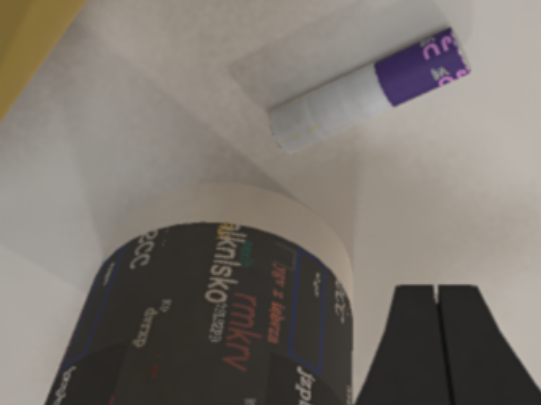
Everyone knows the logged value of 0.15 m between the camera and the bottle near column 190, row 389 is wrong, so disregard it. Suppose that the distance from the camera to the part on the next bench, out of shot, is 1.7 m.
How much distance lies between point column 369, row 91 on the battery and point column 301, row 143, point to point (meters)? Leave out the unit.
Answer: 0.02
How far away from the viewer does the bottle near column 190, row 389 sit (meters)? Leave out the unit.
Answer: 0.13
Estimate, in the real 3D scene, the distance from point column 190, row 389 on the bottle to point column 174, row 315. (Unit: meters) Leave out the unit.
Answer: 0.02
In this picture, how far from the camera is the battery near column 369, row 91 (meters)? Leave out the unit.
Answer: 0.15
